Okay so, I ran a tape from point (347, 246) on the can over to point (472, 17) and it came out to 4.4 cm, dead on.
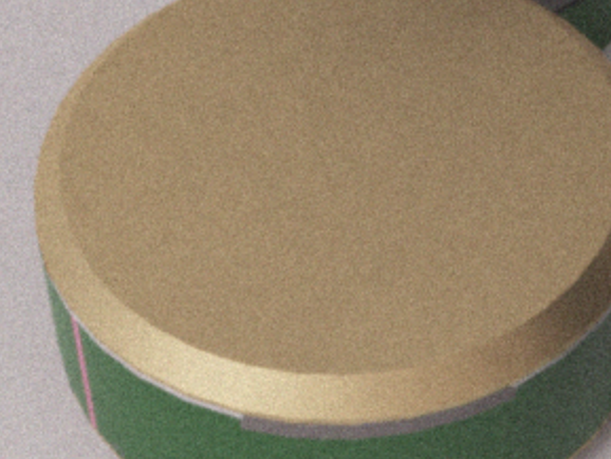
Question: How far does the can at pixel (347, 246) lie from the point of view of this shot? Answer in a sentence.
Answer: The depth is 33 cm.

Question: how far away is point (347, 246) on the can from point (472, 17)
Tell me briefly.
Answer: Straight line: 4.4 cm.

